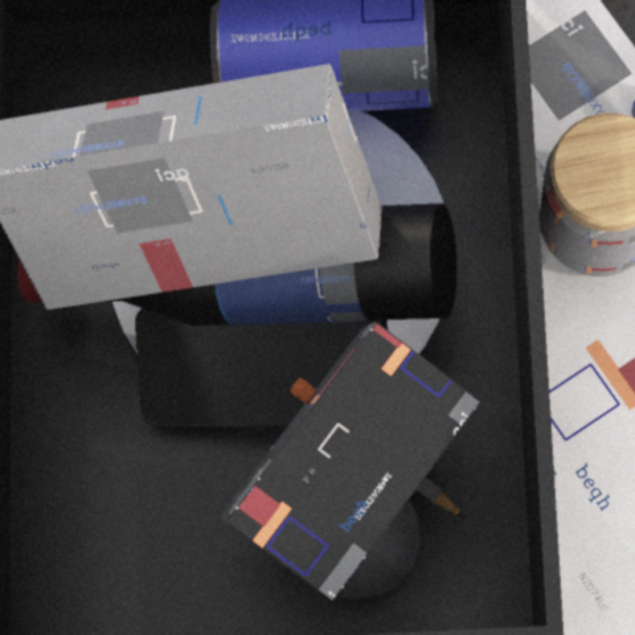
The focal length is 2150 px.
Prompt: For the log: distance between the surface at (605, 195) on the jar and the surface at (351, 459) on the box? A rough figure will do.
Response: 21 cm

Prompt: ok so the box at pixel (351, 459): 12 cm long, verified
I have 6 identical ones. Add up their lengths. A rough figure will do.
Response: 72 cm

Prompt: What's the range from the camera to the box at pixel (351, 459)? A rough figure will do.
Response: 104 cm

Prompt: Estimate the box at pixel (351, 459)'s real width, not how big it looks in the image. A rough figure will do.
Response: 7 cm

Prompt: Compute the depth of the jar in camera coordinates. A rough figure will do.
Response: 113 cm

